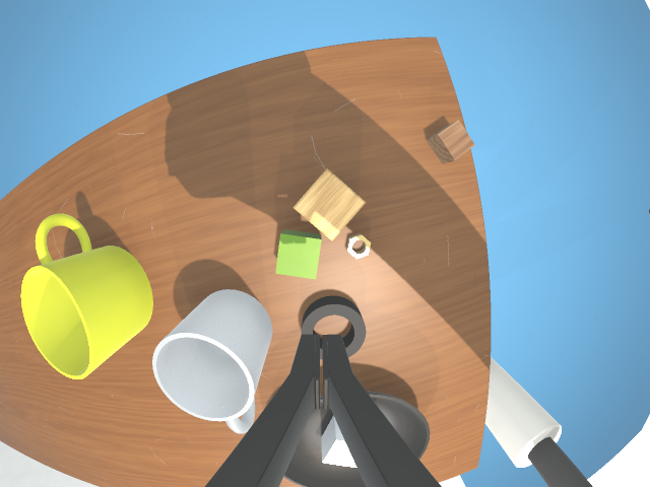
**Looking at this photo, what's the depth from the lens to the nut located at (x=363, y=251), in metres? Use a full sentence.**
The range from the camera to the nut located at (x=363, y=251) is 0.214 m.

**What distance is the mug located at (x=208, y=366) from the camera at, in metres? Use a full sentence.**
Along the camera's viewing axis, the mug located at (x=208, y=366) is 0.202 m out.

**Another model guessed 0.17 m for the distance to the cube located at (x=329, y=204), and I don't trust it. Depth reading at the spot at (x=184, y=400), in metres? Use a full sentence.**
The spot at (x=184, y=400) sits 0.155 m from the camera.

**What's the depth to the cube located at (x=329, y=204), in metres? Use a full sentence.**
The range from the camera to the cube located at (x=329, y=204) is 0.179 m.

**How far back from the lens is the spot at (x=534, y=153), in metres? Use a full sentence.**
The depth of the spot at (x=534, y=153) is 1.09 m.

